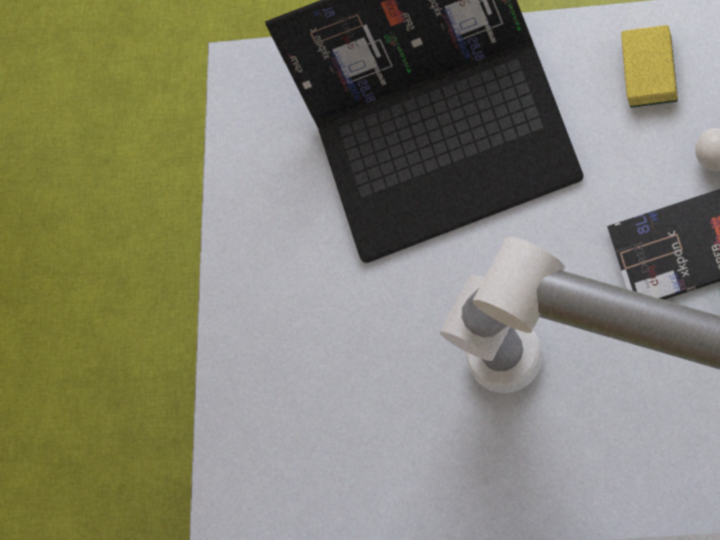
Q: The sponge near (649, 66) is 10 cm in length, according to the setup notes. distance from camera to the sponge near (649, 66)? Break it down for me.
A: True span = 10.0 cm, as given
Opposite edges: (645, 28), (652, 104)
Span in the image = √((652 - 645)² + (104 - 28)²) = 76 px
Focal length ≈ 2110 px
Depth = focal length × true span / span in the image = 2110 × 10.0 / 76 = 277.6 cm
